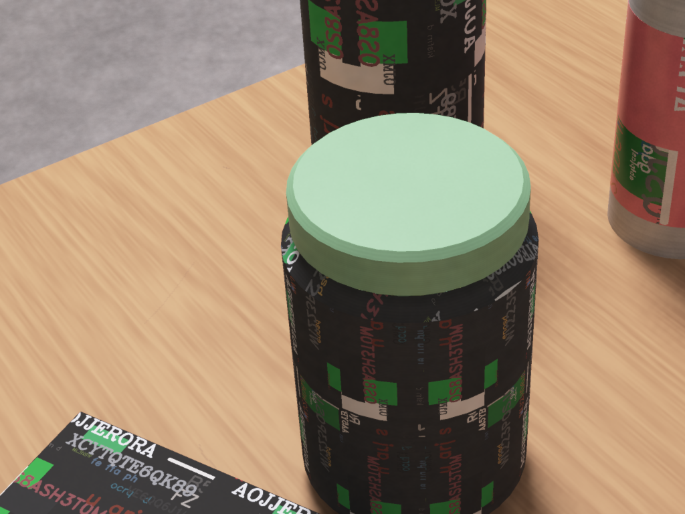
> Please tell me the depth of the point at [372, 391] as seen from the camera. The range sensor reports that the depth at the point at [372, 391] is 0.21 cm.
That 0.21 cm doesn't fit this picture. I'd estimate 36 cm.
